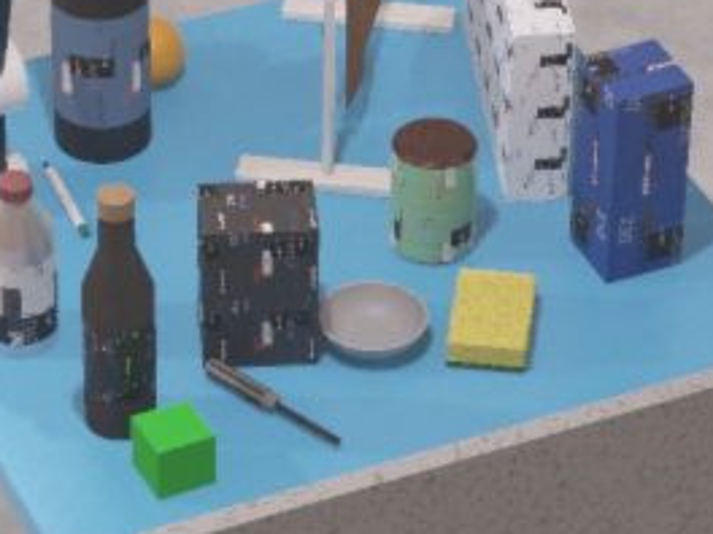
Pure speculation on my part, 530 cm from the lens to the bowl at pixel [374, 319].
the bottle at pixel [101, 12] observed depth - 372 cm
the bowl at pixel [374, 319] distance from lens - 365 cm
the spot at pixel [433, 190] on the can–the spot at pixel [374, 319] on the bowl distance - 12 cm
